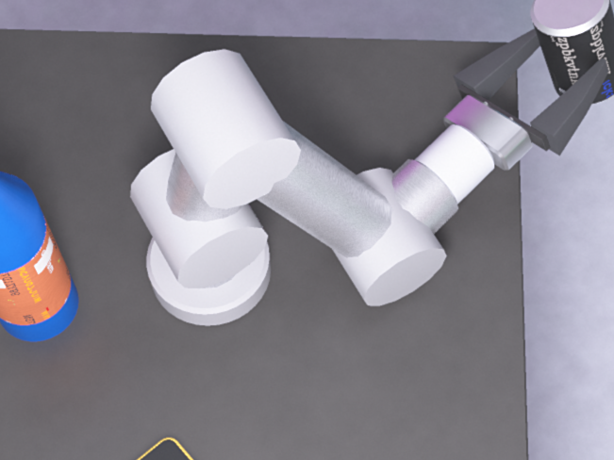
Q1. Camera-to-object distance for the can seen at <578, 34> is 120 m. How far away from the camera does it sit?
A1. 120 m can't be right. It looks like about 122.7 centimeters.

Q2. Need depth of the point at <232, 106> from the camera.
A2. 104.7 centimeters.

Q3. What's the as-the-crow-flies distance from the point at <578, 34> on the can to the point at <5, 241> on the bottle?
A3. Estimated: 54.1 centimeters.

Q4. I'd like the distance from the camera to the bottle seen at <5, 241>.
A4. That's 109.2 centimeters.

